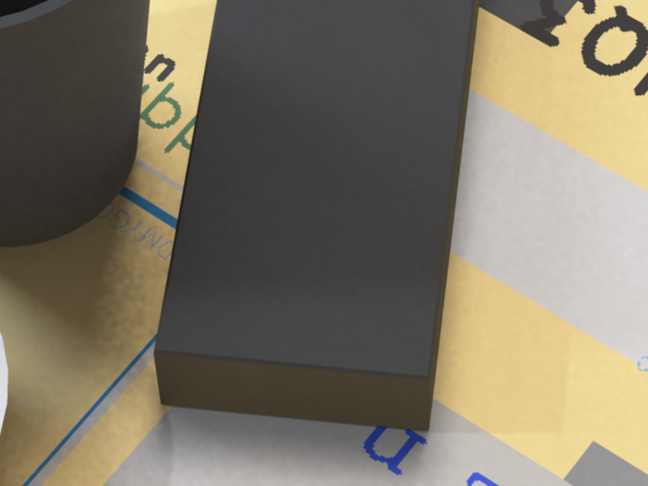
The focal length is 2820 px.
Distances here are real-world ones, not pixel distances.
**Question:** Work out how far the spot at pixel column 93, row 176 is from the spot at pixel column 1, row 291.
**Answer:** ~3.8 cm

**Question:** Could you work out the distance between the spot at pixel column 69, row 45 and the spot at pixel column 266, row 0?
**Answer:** The distance is about 9.8 cm.

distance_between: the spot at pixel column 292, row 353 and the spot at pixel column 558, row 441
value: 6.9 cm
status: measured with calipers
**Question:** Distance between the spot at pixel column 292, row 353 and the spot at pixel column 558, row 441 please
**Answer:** Straight line: 6.9 cm.

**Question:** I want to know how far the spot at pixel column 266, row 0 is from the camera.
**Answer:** Depth: 71.7 cm.

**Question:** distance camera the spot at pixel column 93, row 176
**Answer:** 69.4 cm.

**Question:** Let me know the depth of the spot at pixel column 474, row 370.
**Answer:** Depth: 68.8 cm.

